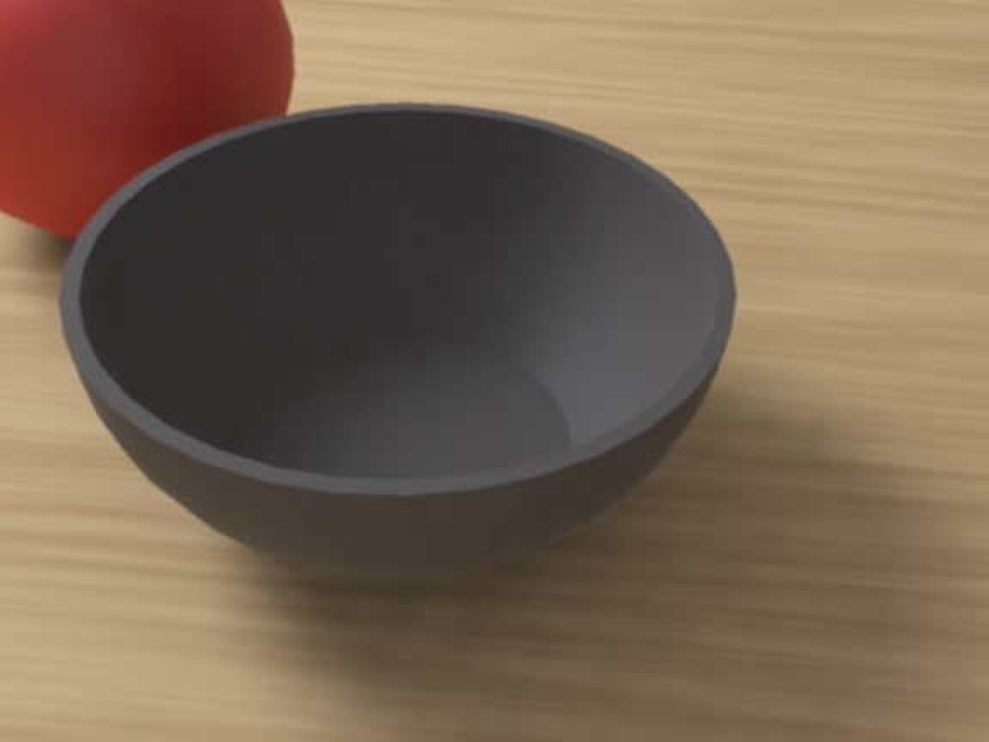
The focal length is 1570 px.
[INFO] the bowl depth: 30.3 cm.
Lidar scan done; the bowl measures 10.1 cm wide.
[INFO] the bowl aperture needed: 10.1 cm.
